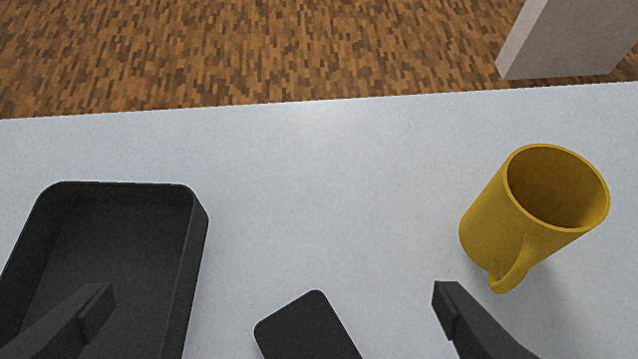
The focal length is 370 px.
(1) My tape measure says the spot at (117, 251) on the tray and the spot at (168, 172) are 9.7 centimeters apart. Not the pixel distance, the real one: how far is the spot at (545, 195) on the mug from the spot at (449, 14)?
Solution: around 192.7 centimeters
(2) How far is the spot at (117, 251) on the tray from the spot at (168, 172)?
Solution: 9.7 centimeters
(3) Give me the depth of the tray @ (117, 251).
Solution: around 35.9 centimeters
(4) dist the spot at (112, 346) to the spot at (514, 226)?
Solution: around 34.2 centimeters
